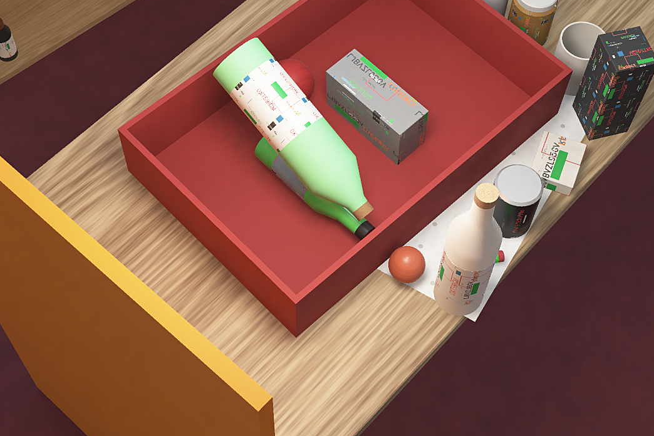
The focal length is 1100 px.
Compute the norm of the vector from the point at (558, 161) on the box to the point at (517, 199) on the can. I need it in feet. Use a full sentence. The segment joining the point at (558, 161) on the box and the point at (517, 199) on the can has a length of 0.6 ft.
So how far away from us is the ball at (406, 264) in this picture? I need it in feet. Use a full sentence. The camera depth at the ball at (406, 264) is 5.4 ft.
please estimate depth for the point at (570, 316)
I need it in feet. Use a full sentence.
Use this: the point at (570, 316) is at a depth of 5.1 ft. The camera depth at the point at (570, 316) is 5.1 ft.
